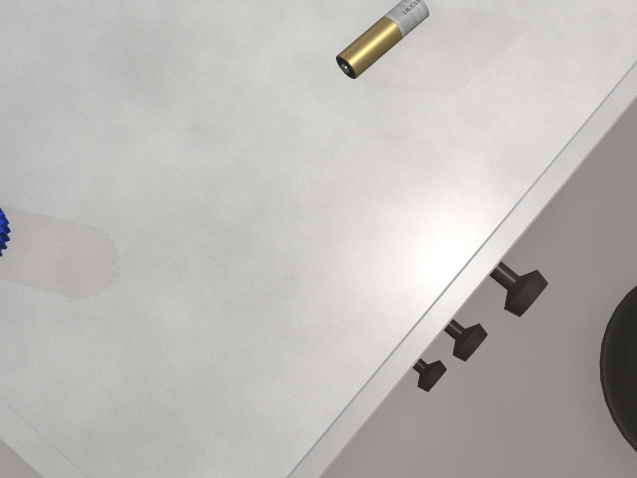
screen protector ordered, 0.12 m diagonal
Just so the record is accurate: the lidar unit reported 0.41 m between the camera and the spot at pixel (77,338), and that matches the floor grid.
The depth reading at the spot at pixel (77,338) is 0.41 m.
